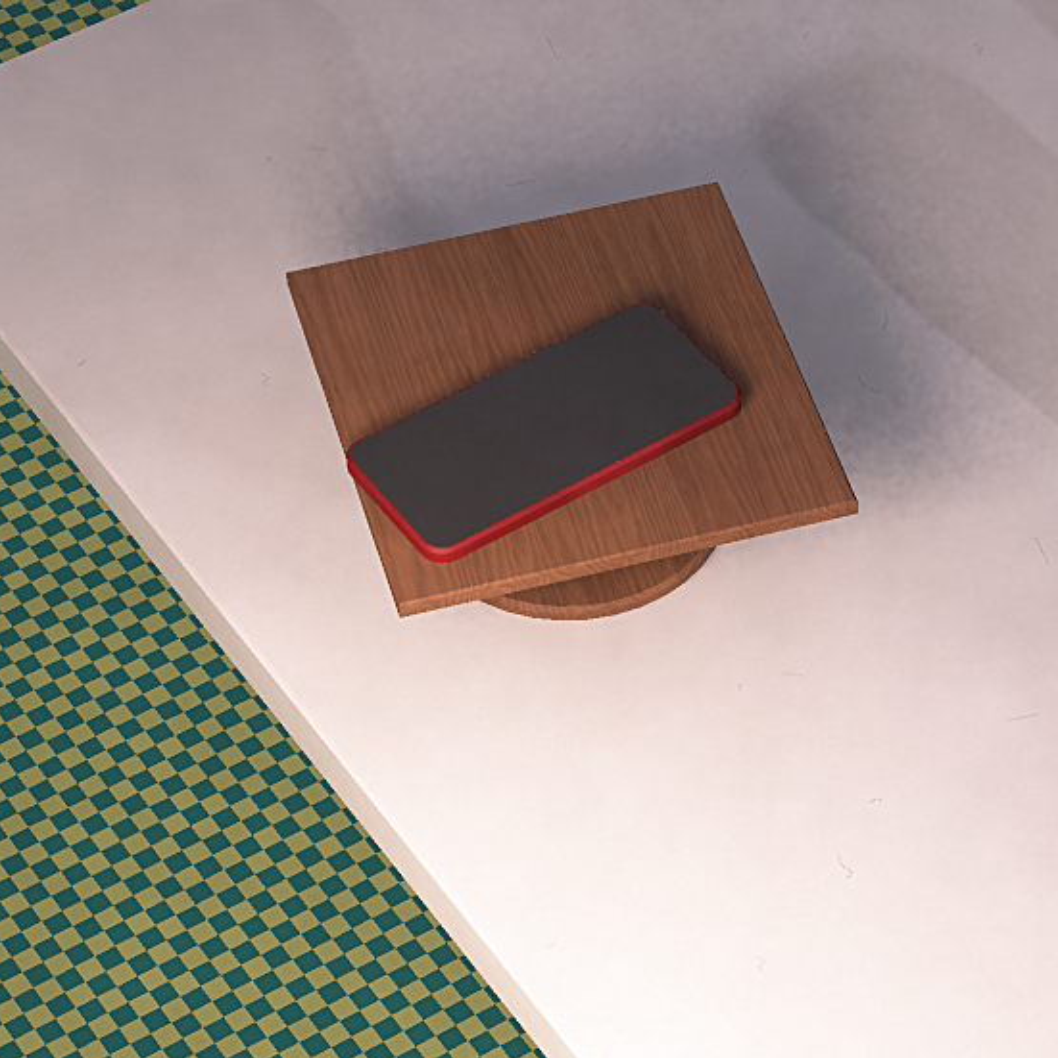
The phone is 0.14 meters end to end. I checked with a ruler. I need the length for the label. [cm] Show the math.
Physical size = 14.0 cm (from the question)
Answer: 14.0 cm
